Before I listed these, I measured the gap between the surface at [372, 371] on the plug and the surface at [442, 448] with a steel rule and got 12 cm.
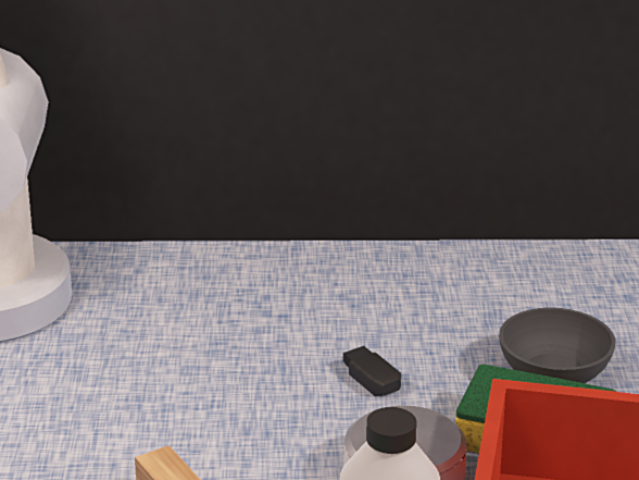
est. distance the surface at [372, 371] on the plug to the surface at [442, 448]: 12 cm
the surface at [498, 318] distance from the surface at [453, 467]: 22.3 cm
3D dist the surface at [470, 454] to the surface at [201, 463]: 17.1 cm
